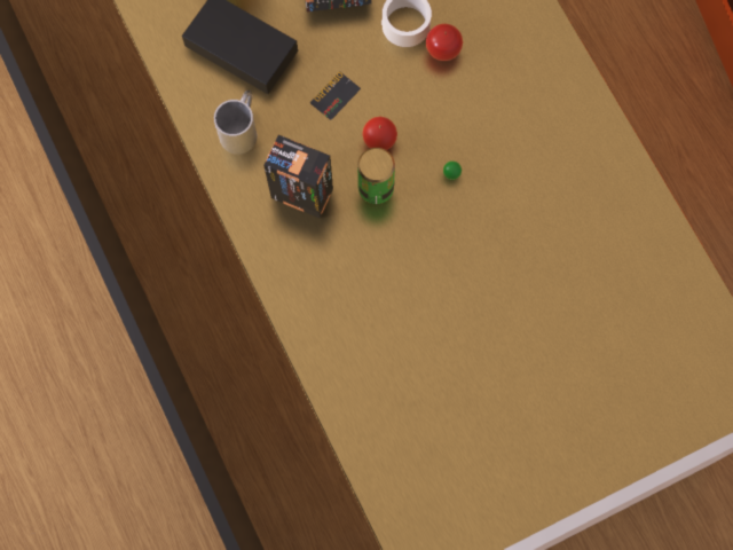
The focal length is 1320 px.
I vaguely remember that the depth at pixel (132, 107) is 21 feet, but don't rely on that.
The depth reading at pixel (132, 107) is 11 feet.
